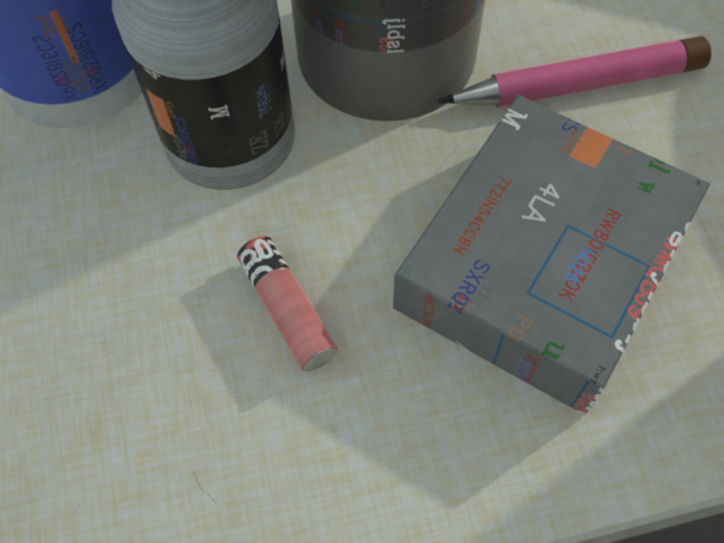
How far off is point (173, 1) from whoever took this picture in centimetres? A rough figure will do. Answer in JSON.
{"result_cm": 25}
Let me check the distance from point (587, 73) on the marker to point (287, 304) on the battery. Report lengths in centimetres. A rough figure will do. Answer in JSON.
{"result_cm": 15}
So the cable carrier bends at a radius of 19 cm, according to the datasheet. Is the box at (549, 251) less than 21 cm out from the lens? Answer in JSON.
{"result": false}
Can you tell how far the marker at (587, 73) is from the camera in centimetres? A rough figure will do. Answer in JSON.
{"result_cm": 33}
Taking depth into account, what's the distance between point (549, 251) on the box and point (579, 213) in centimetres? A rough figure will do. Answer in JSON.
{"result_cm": 2}
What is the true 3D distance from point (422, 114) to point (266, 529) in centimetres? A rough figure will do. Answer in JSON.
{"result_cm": 17}
